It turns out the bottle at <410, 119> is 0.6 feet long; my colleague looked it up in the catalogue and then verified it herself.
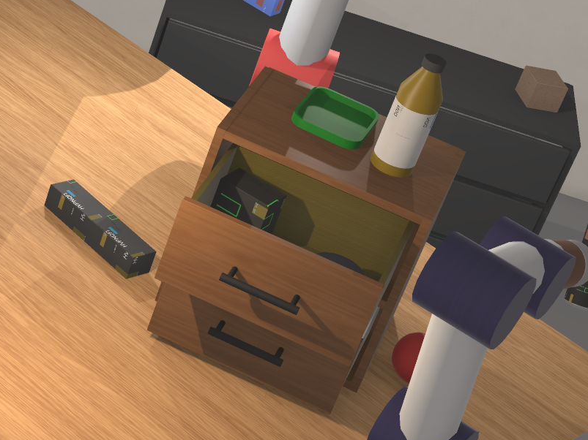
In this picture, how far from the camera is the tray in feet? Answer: 9.1 feet.
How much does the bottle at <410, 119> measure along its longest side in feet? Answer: 0.6 feet.
